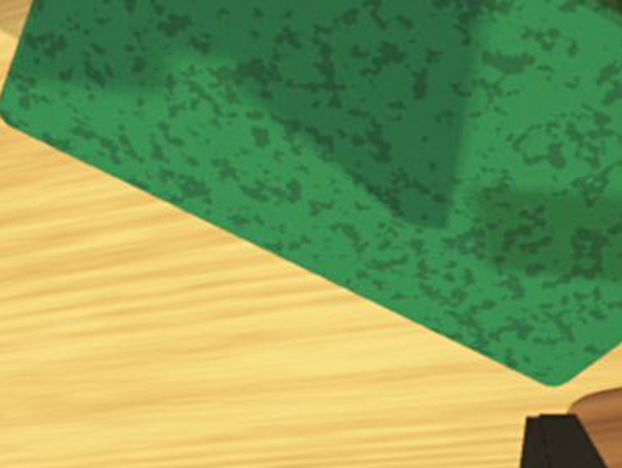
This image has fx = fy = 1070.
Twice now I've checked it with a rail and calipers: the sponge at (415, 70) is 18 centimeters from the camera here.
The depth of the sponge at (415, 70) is 18 centimeters.
